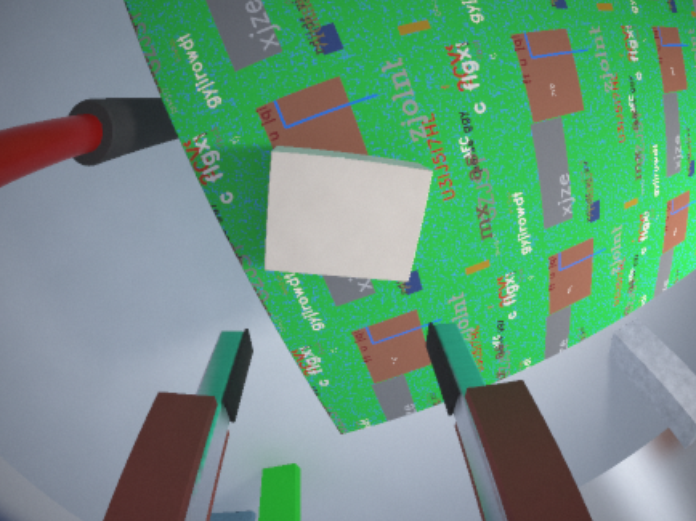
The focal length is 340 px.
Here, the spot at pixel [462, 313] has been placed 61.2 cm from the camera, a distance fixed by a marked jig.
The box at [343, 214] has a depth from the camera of 43.8 cm.
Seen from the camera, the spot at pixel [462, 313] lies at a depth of 61.2 cm.
